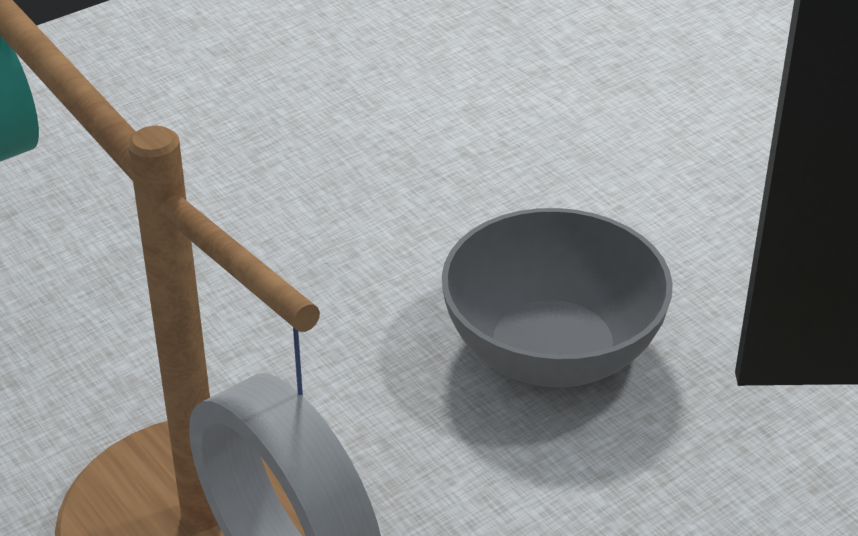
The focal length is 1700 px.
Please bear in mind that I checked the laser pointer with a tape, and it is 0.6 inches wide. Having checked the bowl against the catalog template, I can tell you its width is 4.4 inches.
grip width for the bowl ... 4.4 inches
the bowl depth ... 35.3 inches
